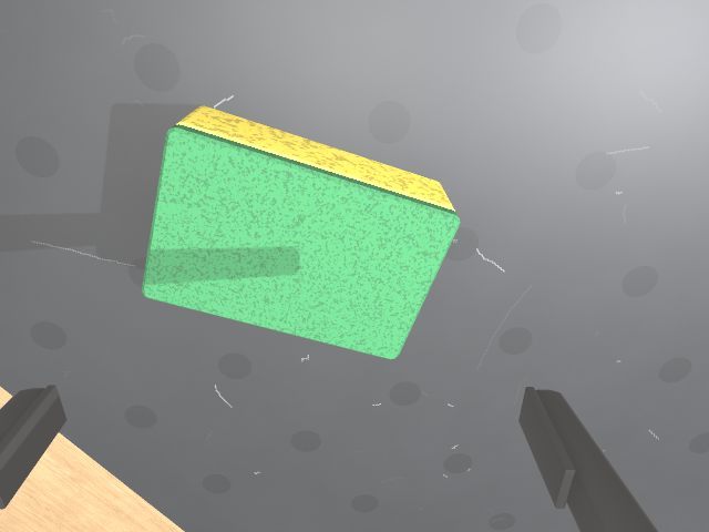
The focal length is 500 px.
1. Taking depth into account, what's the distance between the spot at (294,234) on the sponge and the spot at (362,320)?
0.04 m
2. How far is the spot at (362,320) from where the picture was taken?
0.173 m
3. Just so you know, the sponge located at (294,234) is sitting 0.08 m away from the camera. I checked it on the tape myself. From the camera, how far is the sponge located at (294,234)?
0.08 m
